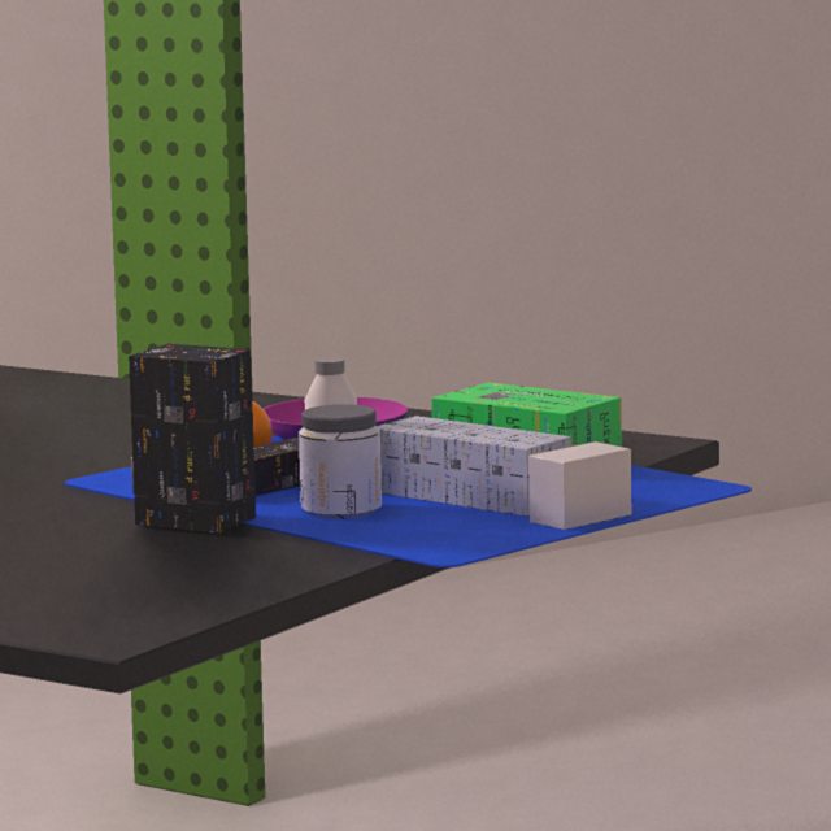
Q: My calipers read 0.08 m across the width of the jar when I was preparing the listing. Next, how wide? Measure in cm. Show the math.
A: Real size ≈ 8.0 cm (your figure)
There's nothing to calculate: the width is 8.0 cm.
